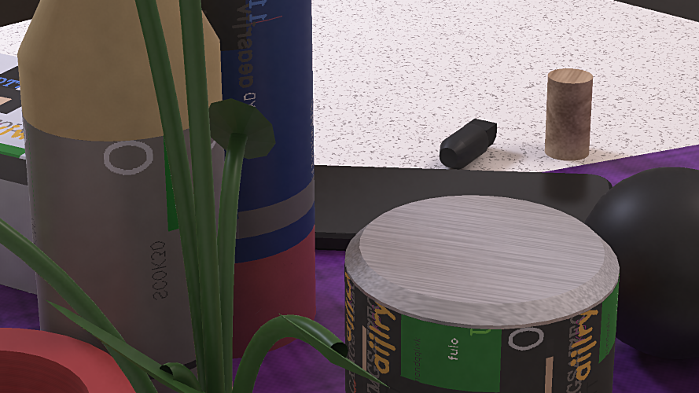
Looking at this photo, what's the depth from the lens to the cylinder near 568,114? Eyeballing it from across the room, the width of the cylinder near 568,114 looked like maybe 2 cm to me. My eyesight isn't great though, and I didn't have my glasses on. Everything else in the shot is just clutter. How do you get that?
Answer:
Actual size ≈ 2.1 cm
Edges: (546, 113), (590, 115)
Size in pixels = √((590 − 546)² + (115 − 113)²) = 44 px
Focal length ≈ 1530 px
Distance from the camera = focal length × actual size ÷ size in pixels = 1530 × 2.1 ÷ 44 = 73.0 cm
